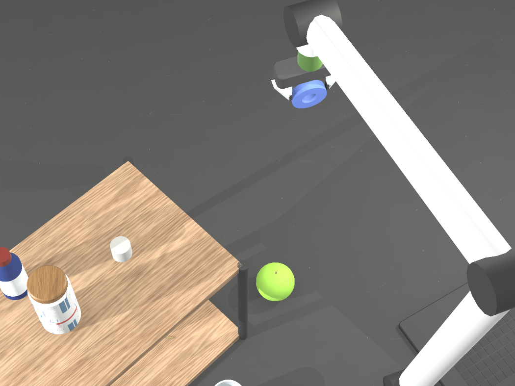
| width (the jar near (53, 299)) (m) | 0.06 |
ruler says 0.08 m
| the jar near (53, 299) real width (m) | 0.08 |
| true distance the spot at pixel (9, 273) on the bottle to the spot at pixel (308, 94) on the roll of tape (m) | 0.82 |
